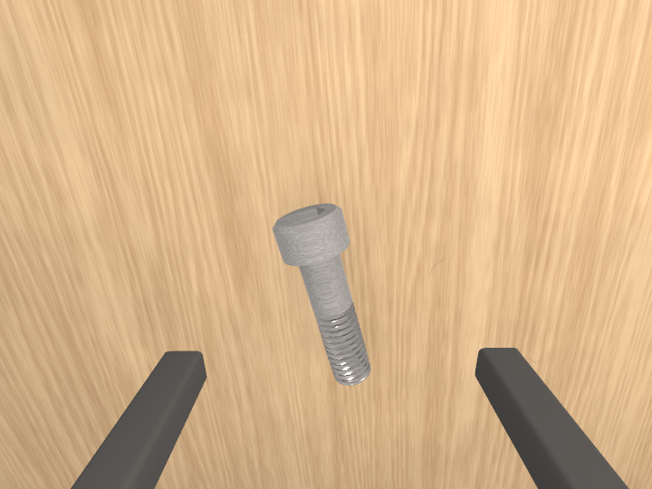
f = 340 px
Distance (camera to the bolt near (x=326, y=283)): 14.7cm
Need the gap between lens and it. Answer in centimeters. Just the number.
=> 14.7
